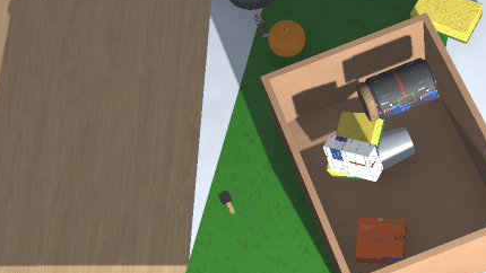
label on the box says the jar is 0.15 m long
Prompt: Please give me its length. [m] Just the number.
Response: 0.15

